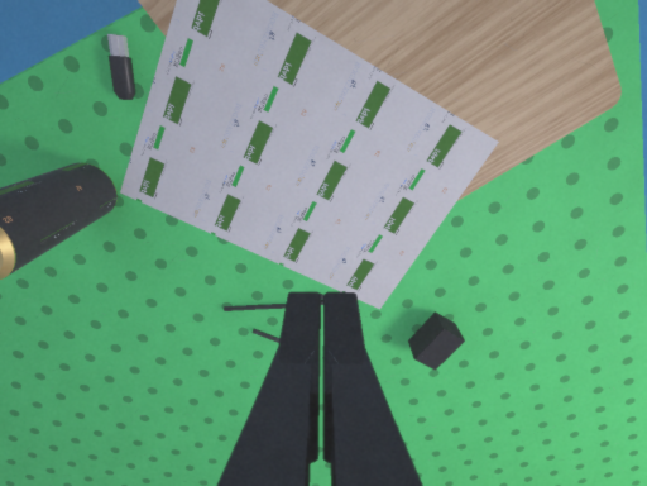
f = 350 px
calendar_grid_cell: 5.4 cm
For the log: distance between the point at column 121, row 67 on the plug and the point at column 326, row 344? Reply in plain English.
The direct distance between the point at column 121, row 67 on the plug and the point at column 326, row 344 works out to 31.1 cm.
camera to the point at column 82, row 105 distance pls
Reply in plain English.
The point at column 82, row 105 is at a depth of 30.9 cm.
